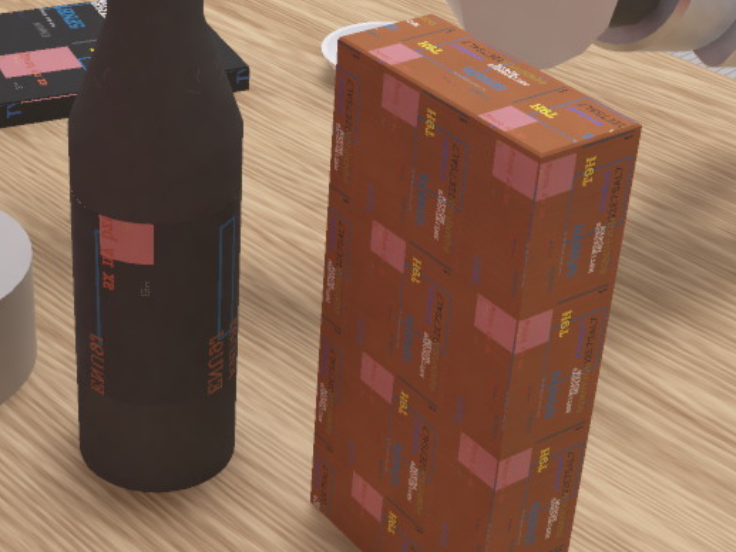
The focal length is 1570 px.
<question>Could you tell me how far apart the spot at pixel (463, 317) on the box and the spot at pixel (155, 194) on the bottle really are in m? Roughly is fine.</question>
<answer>Around 0.11 m.</answer>
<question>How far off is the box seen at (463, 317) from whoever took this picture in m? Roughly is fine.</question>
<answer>Around 0.47 m.</answer>
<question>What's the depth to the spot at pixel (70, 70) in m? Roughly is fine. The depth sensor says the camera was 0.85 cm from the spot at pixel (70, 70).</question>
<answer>0.85 cm can't be right. It looks like about 0.85 m.</answer>
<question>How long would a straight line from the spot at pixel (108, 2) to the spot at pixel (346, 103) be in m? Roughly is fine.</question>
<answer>Around 0.09 m.</answer>
